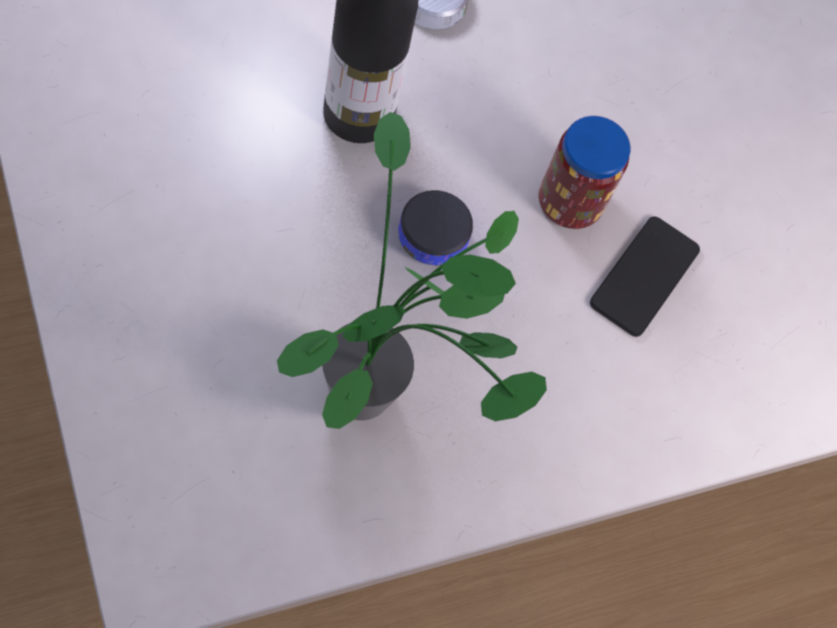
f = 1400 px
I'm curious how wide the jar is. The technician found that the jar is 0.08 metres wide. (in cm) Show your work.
Physical size ~ 8.0 cm (your figure)
Answer: 8.0 cm
